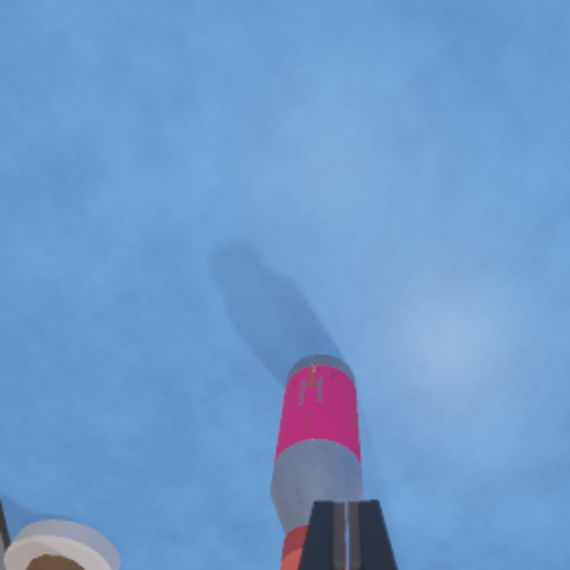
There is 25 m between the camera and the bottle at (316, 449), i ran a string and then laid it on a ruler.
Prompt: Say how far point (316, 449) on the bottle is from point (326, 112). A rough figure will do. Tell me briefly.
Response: Somewhere around 18 centimeters.

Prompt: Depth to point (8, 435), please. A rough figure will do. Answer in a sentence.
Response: I'd say 39 centimeters.

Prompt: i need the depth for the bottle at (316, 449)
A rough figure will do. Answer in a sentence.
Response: About 25 centimeters, going by the photo. Is 25 m a typo?

